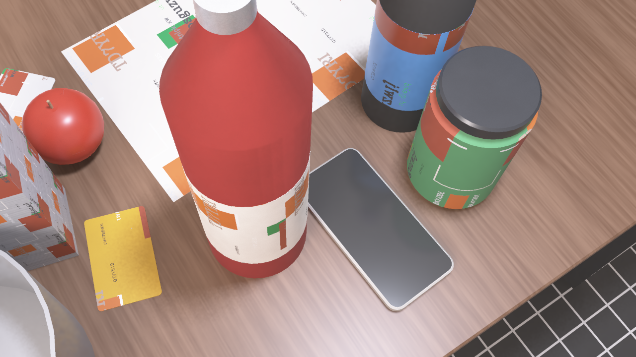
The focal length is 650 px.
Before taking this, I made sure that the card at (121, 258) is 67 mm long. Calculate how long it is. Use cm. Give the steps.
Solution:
True size = 6.7 cm, as given
No estimate is needed, so the answer is 6.7 cm.
